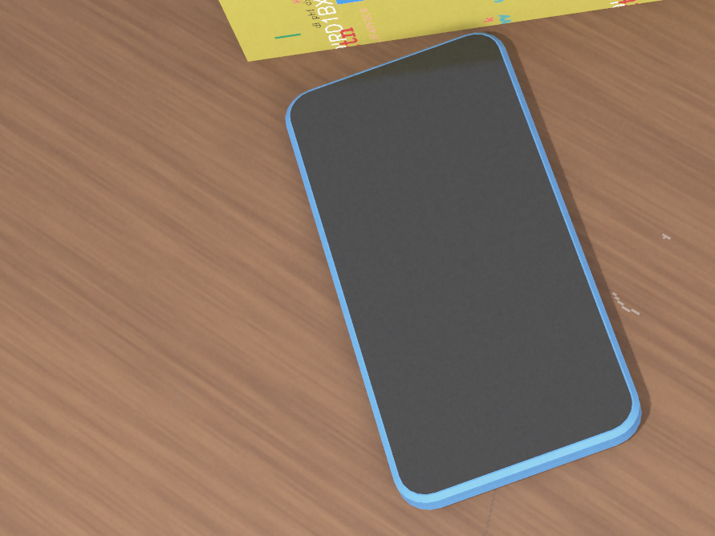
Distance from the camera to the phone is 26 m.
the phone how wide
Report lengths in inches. 2.9 inches
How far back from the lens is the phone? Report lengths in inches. I think there's been a mix-up: it looks like 26.1 inches, not 26 m.
